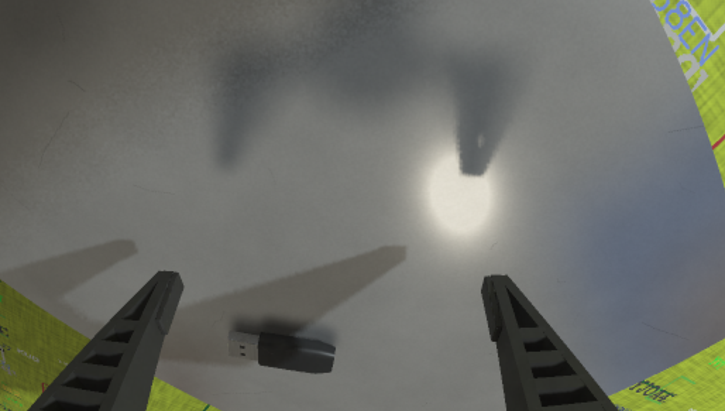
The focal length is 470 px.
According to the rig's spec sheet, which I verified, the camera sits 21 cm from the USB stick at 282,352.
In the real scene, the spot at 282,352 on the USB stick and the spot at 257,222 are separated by 7 cm, point to point.
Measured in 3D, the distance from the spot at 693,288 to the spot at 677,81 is 12 cm.
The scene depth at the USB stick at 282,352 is 21 cm.
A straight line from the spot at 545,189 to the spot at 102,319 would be 23 cm long.
